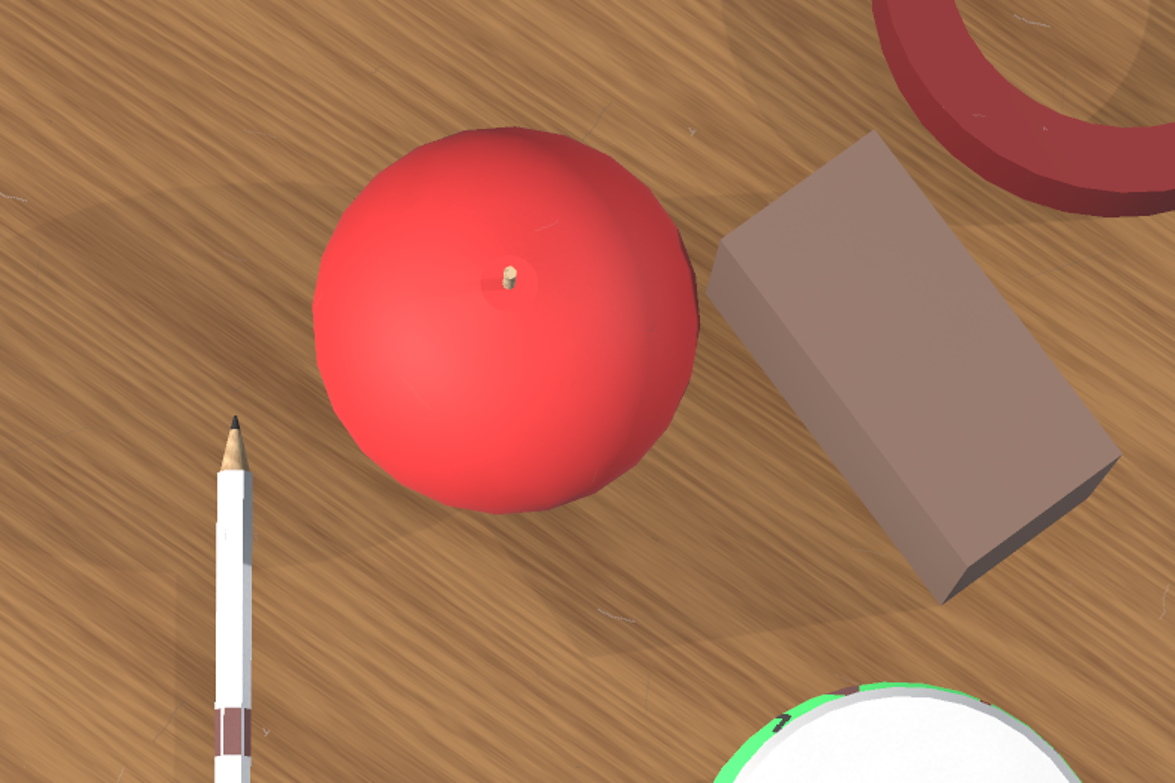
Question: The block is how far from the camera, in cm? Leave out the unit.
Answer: 103.5

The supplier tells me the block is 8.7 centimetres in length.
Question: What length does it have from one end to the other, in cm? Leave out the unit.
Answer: 8.7

